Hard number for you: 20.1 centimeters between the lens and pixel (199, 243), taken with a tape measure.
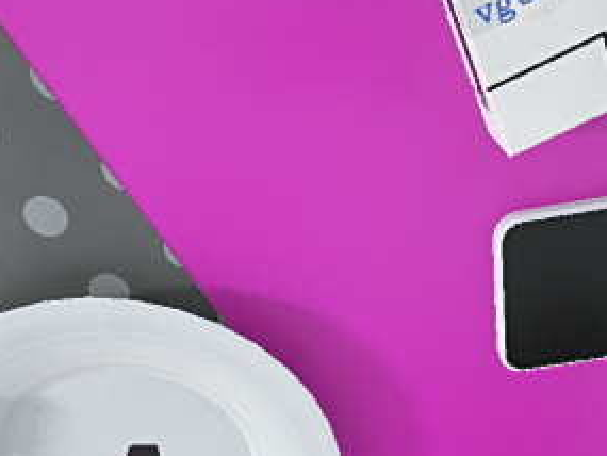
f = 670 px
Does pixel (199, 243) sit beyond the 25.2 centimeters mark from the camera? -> no
